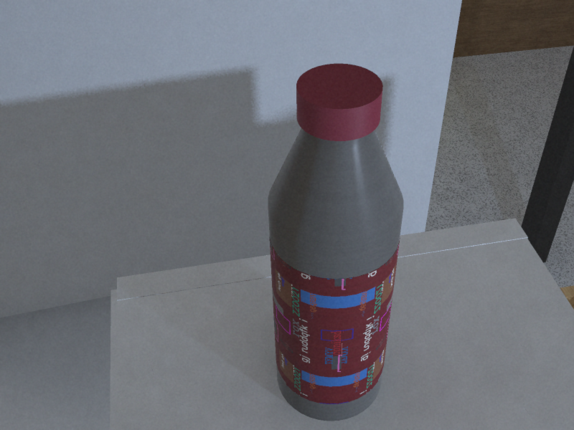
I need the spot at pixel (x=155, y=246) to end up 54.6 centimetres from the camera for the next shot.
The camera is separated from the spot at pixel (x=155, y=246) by 73.5 centimetres.
